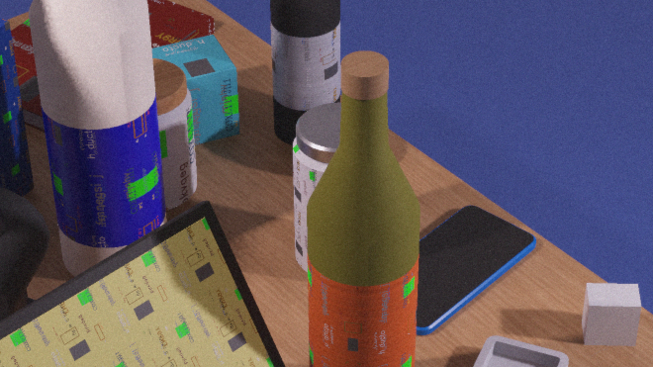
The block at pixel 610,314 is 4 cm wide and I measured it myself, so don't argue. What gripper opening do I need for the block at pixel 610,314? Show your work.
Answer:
Actual size ≈ 4.0 cm (from the question)
Answer: 4.0 cm
